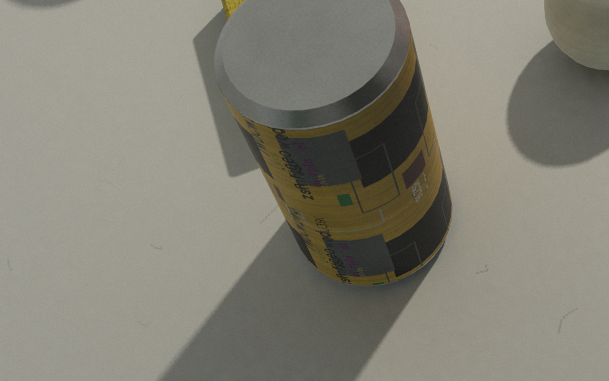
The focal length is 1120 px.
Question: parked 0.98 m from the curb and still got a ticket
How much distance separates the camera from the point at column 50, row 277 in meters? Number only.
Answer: 0.487

